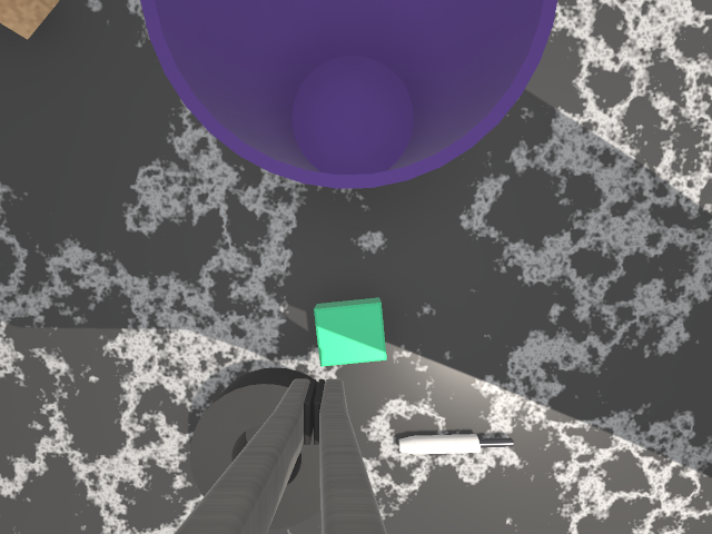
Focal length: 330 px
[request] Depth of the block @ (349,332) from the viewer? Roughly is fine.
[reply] Looks like 15 centimetres.
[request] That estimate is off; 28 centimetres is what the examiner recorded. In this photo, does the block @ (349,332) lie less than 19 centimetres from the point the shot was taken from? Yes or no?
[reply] no
